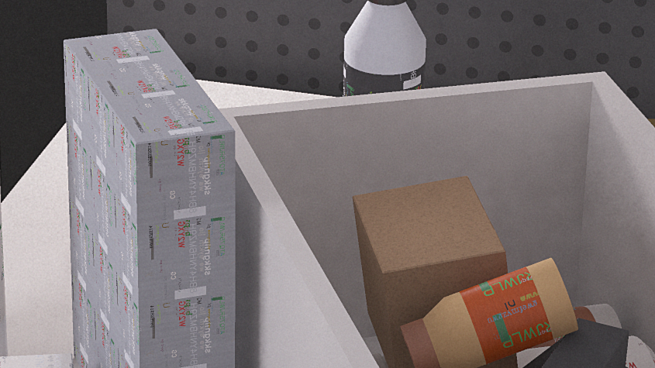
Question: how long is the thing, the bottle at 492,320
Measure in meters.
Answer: 0.09 m

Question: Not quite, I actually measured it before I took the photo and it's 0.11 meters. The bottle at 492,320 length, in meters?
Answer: 0.11 m

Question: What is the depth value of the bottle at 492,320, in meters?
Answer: 1.74 m

